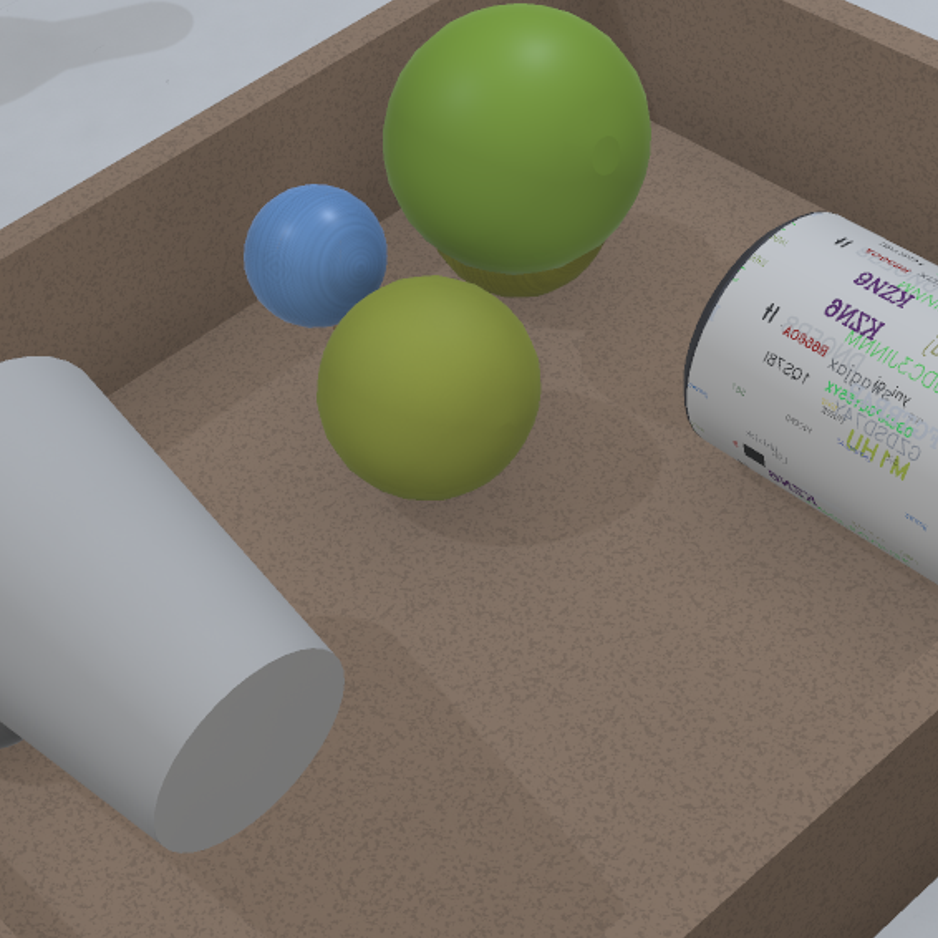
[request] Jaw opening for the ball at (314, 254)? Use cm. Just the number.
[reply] 4
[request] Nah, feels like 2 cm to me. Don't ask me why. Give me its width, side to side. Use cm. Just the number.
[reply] 4
